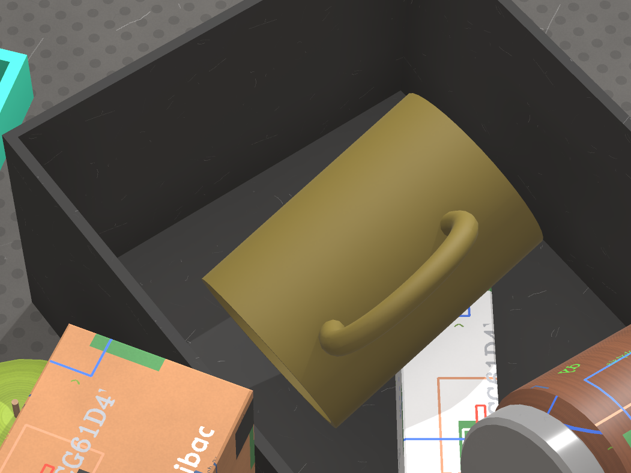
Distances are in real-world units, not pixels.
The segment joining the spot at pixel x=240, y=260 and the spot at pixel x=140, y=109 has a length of 79 mm.
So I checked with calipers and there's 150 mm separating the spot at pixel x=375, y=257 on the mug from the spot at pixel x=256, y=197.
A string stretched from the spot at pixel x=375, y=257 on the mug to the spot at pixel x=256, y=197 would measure 150 mm.
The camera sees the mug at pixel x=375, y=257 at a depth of 855 mm.
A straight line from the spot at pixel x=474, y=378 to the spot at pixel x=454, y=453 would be 35 mm long.
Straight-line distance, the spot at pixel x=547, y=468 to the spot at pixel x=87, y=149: 236 mm.
